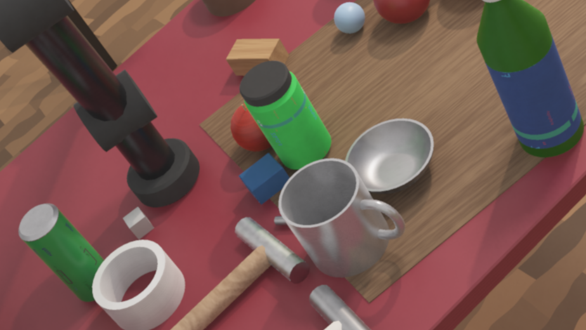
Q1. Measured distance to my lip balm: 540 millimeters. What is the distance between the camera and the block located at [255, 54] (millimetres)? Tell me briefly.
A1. The block located at [255, 54] sits about 1454 millimeters away.

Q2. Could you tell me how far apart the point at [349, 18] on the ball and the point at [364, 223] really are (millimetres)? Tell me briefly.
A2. roughly 363 millimeters

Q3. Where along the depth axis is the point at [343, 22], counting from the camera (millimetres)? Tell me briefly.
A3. That's 1427 millimeters.

